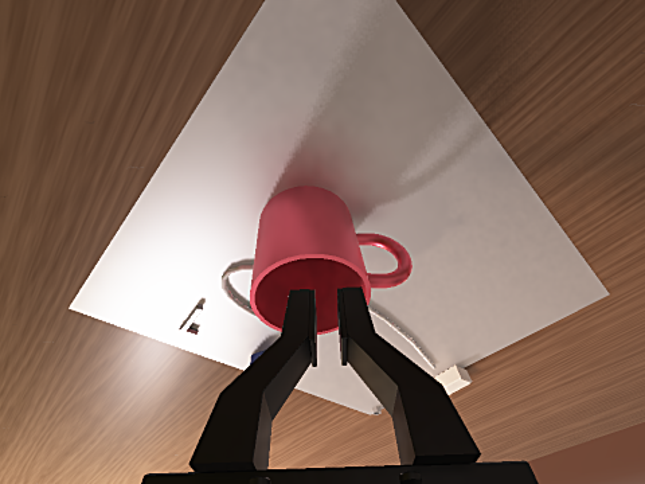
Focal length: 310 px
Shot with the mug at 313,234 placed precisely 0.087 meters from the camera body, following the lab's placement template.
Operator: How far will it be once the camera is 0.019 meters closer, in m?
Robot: 0.068
